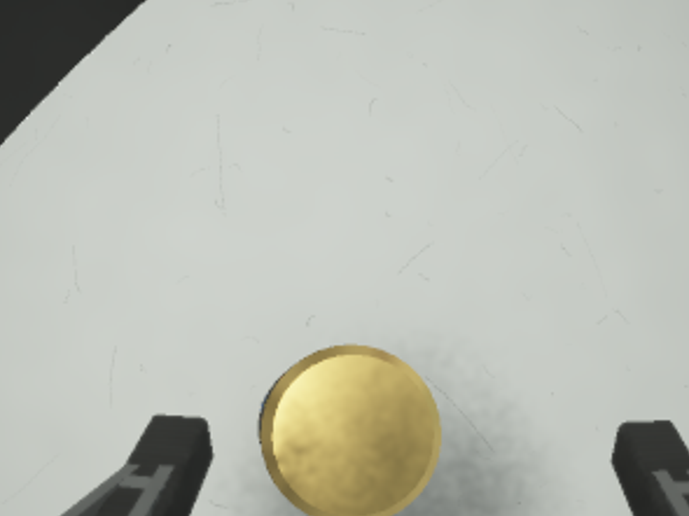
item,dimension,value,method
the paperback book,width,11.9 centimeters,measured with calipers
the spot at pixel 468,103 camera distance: 39.9 centimeters
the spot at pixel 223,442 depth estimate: 33.5 centimeters
